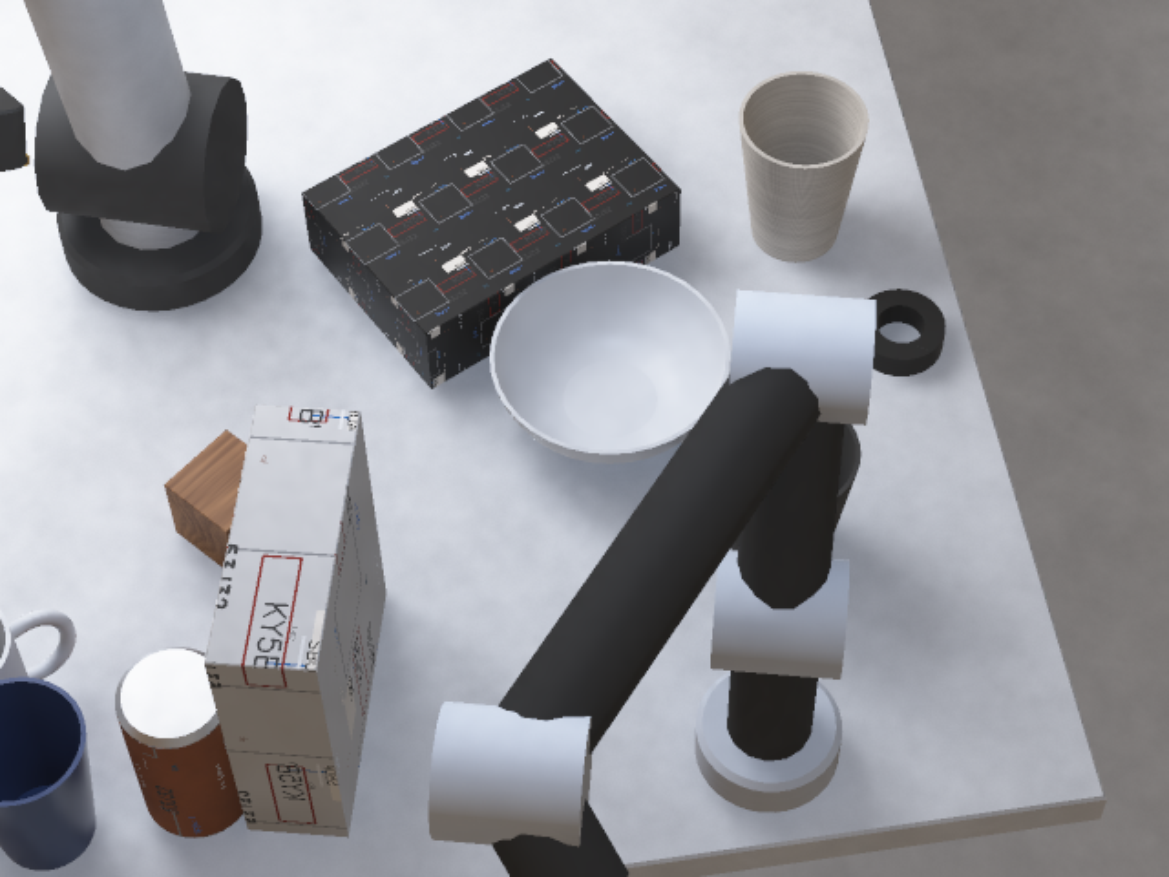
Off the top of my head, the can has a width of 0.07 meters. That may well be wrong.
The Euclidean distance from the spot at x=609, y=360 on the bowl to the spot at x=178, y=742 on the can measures 0.44 meters.
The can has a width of 0.06 meters.
